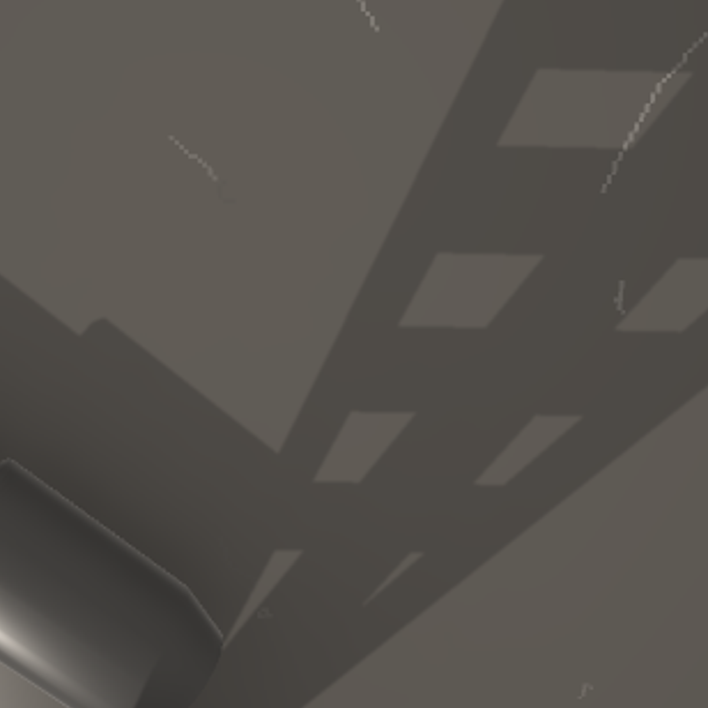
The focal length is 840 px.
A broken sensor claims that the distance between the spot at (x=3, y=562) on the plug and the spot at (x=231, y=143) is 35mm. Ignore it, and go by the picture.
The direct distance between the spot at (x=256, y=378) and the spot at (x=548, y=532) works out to 36mm.
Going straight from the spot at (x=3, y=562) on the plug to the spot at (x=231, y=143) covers 43mm.
